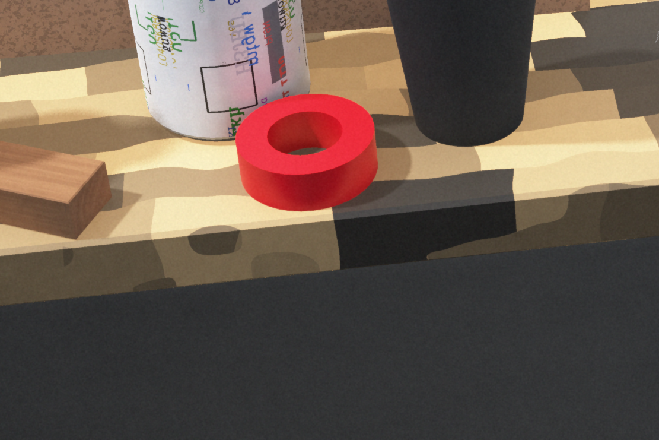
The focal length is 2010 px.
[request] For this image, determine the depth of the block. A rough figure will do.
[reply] 83 cm
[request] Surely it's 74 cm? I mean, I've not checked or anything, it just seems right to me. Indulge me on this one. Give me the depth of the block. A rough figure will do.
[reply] 83 cm
